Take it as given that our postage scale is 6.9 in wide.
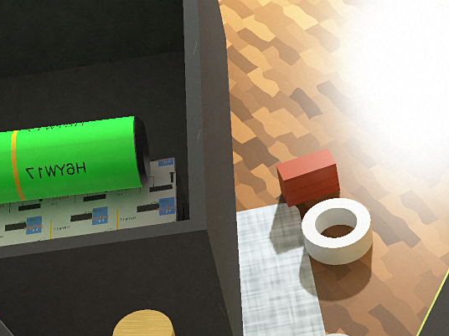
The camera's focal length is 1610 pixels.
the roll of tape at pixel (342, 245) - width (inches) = 2
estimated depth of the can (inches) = 46.4
